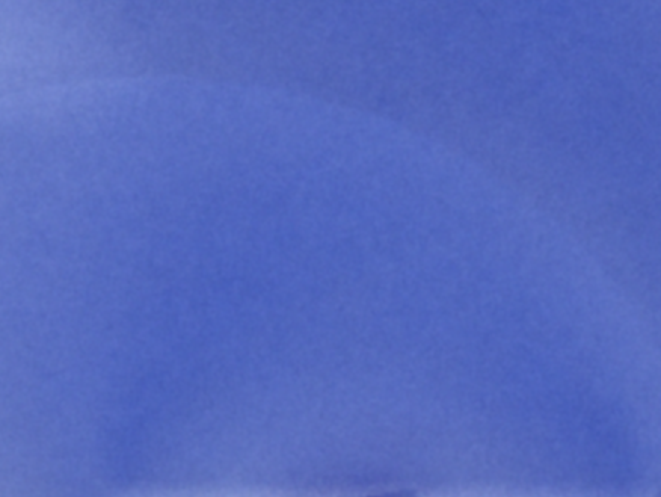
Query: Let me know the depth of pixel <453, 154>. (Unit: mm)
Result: approx. 100 millimetres
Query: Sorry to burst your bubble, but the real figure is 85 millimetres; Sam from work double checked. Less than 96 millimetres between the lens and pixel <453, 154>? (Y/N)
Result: Y
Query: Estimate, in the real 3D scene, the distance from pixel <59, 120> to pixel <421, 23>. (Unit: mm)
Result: approx. 34 millimetres
